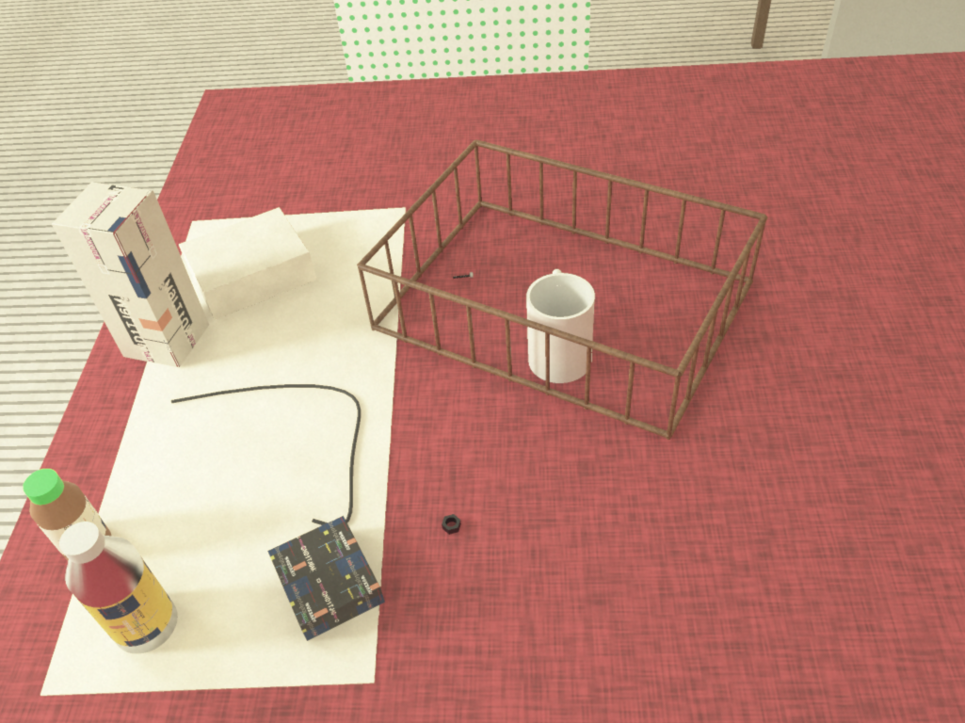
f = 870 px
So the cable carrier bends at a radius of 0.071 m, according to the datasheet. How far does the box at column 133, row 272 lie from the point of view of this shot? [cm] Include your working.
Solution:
Real size ≈ 20.9 cm
Opposite edges: (89, 184), (184, 359)
Apparent size = √((184 - 89)² + (359 - 184)²) = 199 px
Depth = focal length · real size / apparent size = 870 · 20.9 / 199 = 91.4 cm
